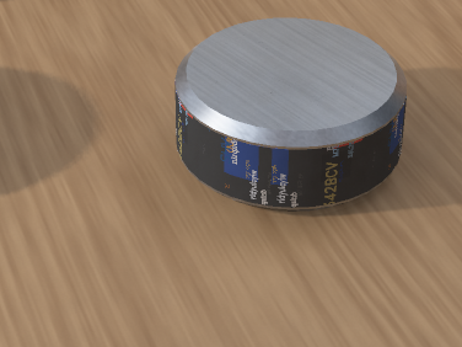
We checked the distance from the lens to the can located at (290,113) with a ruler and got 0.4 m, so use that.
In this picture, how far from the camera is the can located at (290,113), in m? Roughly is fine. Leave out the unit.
0.4

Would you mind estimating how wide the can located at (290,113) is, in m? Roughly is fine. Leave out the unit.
0.07

